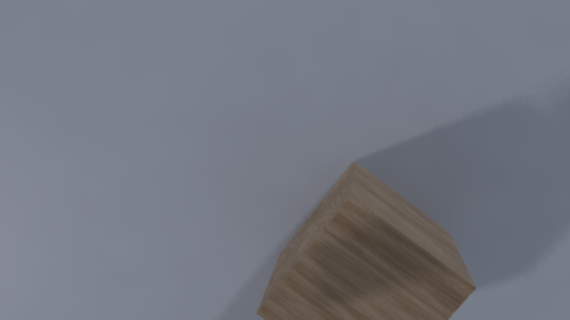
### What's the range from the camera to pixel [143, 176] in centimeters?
21.2

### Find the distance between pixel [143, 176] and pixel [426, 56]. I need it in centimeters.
11.6

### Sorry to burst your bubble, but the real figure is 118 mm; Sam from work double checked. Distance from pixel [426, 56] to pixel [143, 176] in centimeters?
11.8

